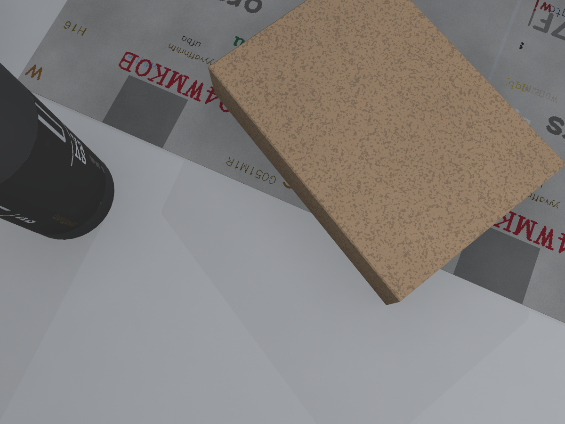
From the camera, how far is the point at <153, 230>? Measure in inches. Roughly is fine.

11 inches

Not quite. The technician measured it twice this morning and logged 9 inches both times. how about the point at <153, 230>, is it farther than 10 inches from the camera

No

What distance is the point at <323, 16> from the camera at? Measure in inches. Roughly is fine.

9 inches

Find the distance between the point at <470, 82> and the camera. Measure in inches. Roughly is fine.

9 inches

